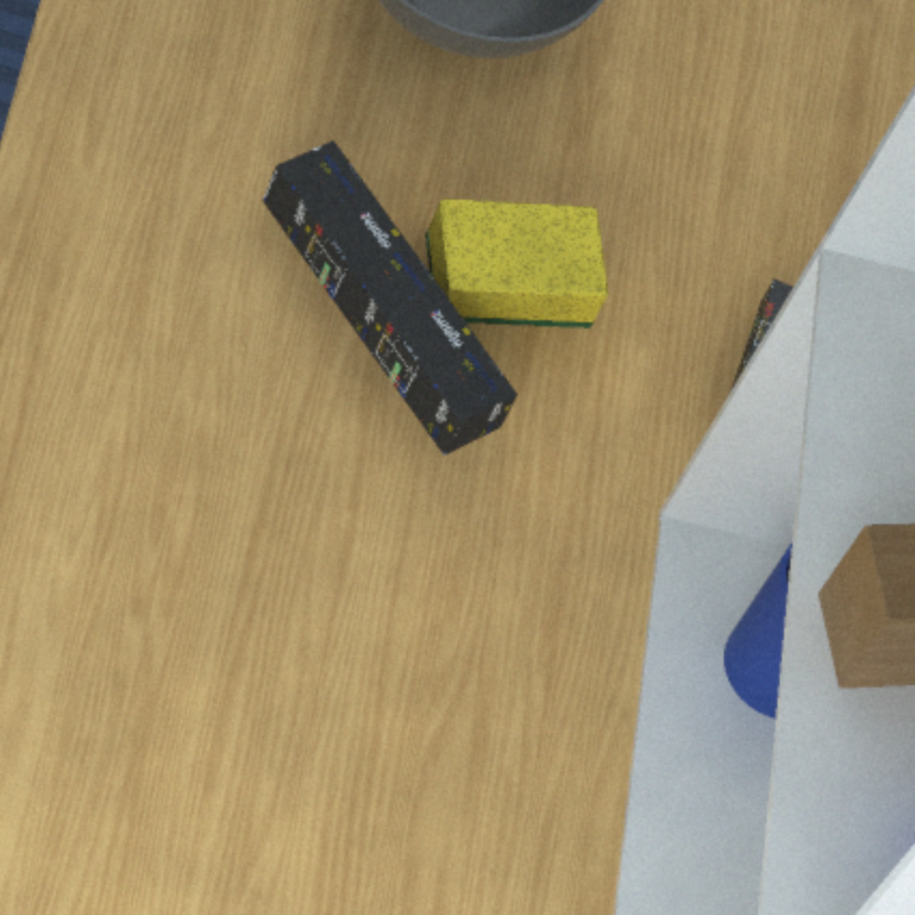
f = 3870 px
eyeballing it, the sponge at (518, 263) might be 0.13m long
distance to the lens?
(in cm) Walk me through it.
Actual size ~ 10.5 cm
Endpoints: (429, 259), (605, 267)
Size in pixels = sqrt((605 - 429)**2 + (267 - 259)**2) = 176 px
Distance from the camera = focal length * actual size / size in pixels = 3870 * 10.5 / 176 = 230.9 cm
